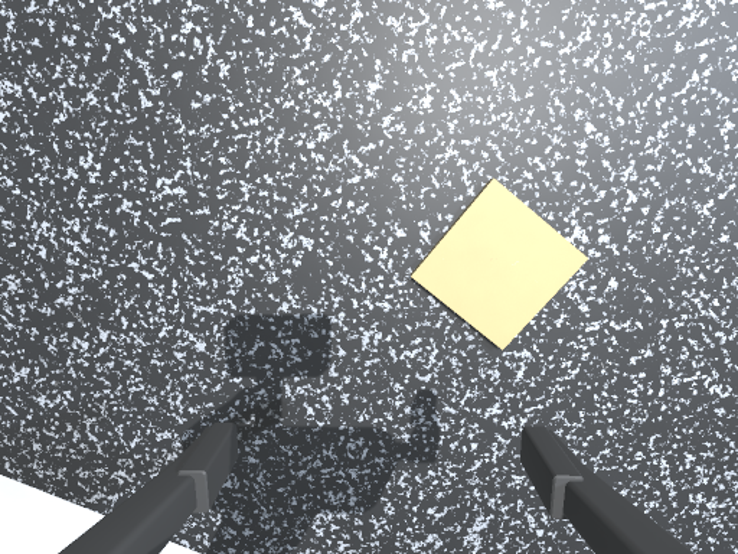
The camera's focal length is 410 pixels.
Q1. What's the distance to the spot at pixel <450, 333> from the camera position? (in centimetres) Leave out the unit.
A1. 26.2

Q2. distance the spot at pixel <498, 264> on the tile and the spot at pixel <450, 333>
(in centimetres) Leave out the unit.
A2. 5.3

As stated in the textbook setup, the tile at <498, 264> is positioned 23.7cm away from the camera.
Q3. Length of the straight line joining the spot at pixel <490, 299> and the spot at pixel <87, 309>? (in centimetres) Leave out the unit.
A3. 24.8

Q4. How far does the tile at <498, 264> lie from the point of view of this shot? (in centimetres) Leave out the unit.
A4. 23.7

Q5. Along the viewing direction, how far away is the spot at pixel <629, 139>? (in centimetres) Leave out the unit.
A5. 22.6

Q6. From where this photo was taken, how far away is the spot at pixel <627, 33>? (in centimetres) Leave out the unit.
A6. 21.6

